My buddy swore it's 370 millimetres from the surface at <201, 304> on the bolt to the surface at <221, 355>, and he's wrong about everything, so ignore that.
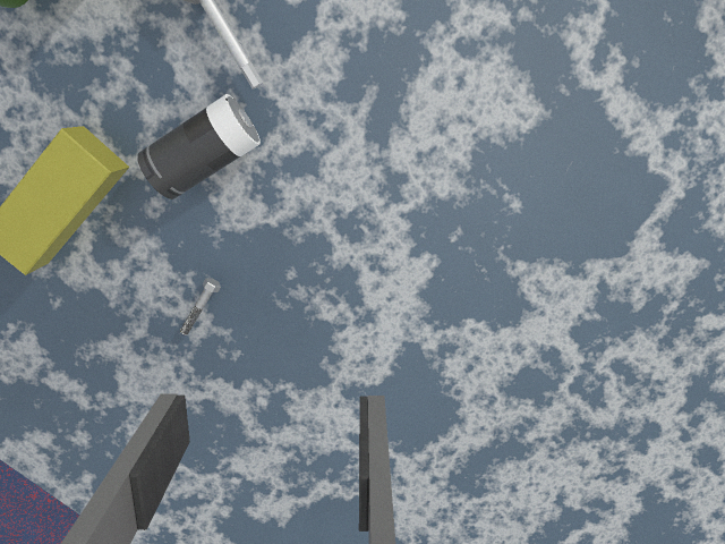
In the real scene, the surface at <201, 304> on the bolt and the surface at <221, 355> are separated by 34 millimetres, point to point.
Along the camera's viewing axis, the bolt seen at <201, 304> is 282 millimetres out.
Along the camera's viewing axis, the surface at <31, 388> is 306 millimetres out.
